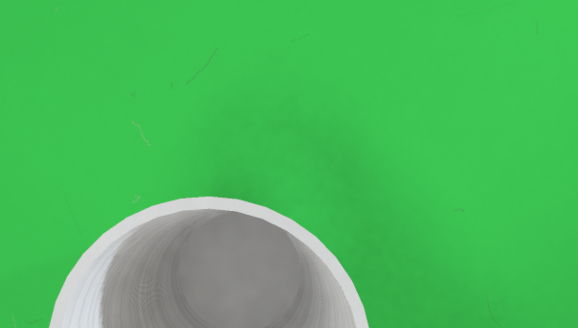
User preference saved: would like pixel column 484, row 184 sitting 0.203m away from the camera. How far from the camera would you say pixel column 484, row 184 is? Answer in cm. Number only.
24.2
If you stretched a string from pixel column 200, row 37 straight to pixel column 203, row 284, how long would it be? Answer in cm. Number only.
10.3
